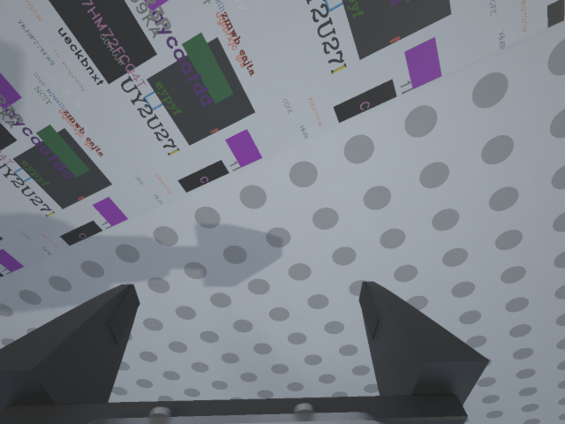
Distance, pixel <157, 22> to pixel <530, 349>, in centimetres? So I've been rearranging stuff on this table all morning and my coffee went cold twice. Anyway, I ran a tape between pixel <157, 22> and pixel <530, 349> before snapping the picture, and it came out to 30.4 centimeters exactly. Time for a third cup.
30.4 centimeters.

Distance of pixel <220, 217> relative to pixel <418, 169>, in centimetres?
10.5 centimeters.

